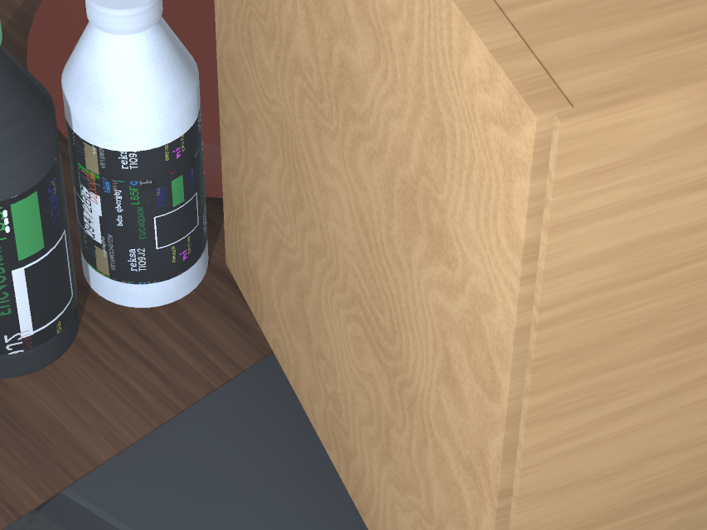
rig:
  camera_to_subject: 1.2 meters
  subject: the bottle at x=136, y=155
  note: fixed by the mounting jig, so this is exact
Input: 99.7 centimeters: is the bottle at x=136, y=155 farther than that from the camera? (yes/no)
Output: Yes
